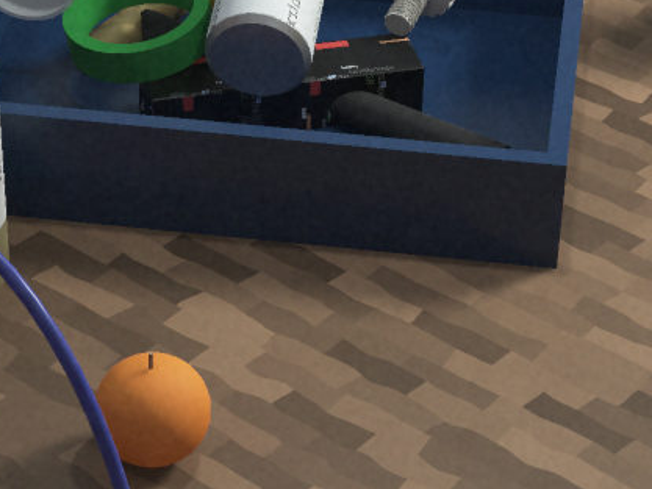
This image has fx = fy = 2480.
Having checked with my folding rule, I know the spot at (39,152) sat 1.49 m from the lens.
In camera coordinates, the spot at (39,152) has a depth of 1.49 m.
